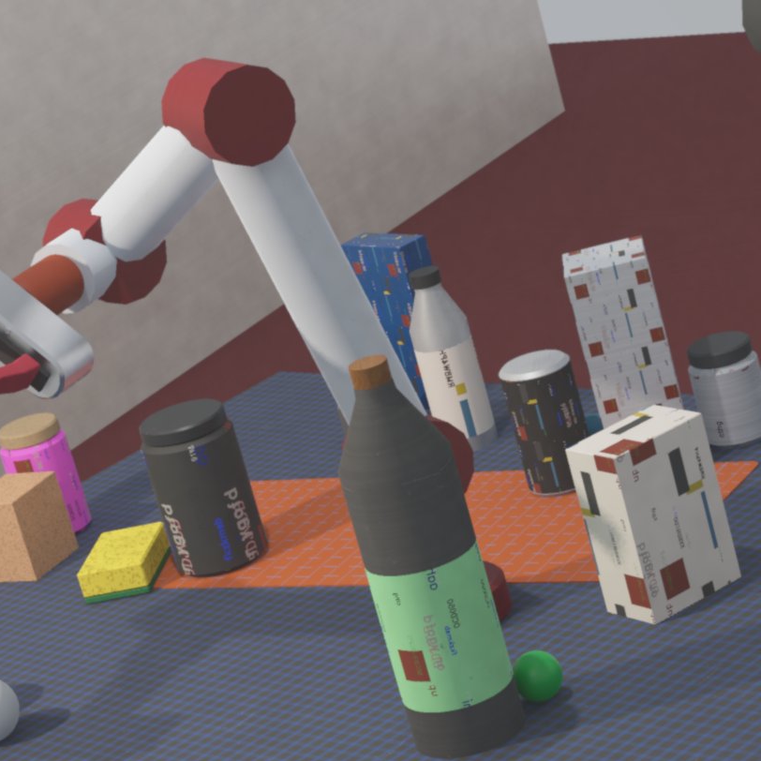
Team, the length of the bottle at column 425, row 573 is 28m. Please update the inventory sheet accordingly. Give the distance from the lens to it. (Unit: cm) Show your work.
28m can't be right, so I'll go by the picture.
Physical span ≈ 31.7 cm
Endpoints: (365, 357), (477, 752)
Span in pixels = √((477 - 365)² + (752 - 357)²) = 411 px
Focal length ≈ 3020 px
Distance from the camera = focal length · physical span / span in pixels = 3020 · 31.7 / 411 = 232.9 cm
